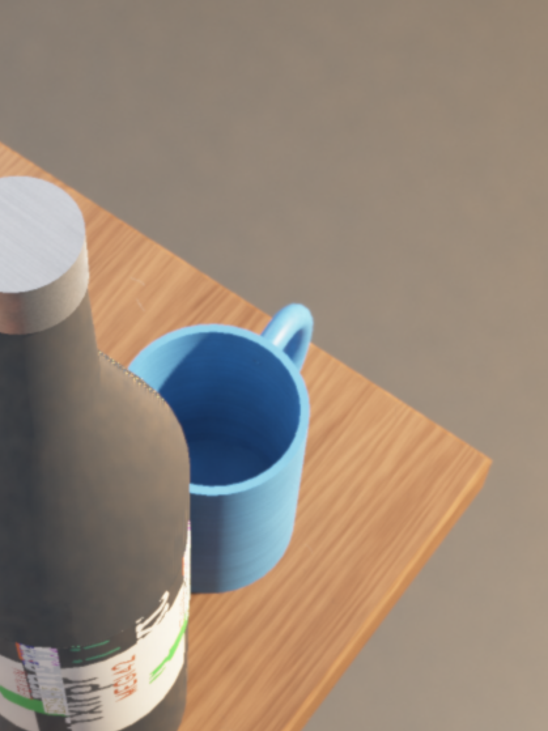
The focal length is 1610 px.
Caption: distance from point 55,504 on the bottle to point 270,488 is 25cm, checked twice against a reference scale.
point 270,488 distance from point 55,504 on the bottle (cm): 25
